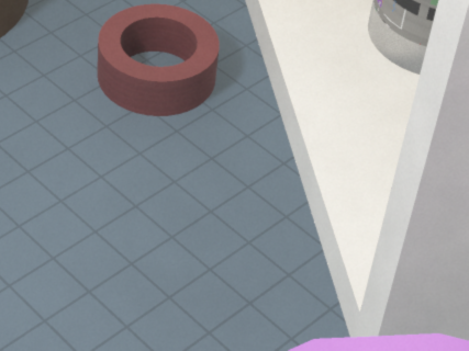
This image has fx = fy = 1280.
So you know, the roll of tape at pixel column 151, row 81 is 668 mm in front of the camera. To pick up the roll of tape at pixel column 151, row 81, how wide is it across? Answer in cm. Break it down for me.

Depth ~ 66.8 cm (as stated)
Edges: (98, 58), (217, 62)
Size in pixels = sqrt((217 - 98)**2 + (62 - 58)**2) = 119 px
Real size = depth * size in pixels / focal length = 66.8 * 119 / 1280 = 6.2 cm
